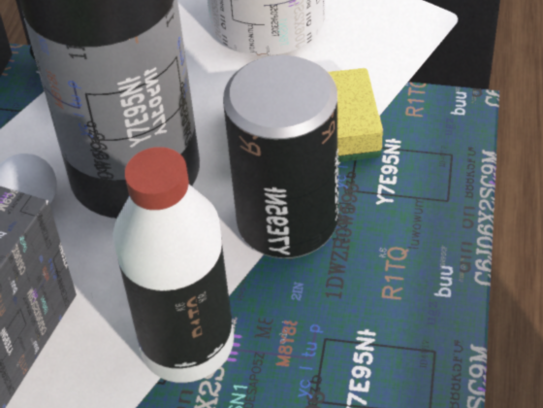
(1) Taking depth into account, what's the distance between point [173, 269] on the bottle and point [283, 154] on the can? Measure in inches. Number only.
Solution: 3.8
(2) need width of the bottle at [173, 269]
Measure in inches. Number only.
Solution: 2.1
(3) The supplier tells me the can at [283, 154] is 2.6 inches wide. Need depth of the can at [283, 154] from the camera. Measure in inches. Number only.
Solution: 25.2
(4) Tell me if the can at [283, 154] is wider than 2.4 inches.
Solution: Yep
